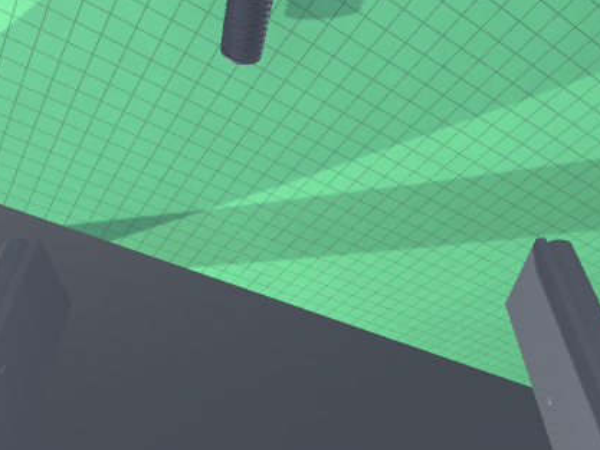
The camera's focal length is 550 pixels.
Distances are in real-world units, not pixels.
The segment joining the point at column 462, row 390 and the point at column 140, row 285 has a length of 1339 mm.
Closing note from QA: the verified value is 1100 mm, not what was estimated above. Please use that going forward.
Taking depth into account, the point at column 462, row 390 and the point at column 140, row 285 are 1100 mm apart.
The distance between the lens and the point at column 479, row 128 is 266 mm.
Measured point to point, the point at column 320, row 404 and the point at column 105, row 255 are 972 mm apart.
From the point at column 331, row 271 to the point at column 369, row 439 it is 1954 mm.
